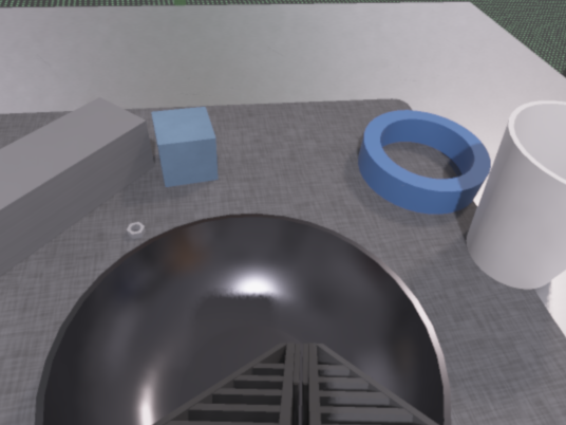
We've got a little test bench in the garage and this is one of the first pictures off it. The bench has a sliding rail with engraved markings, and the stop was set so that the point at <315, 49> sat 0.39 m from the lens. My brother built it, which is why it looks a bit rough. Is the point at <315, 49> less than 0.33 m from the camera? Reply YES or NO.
NO

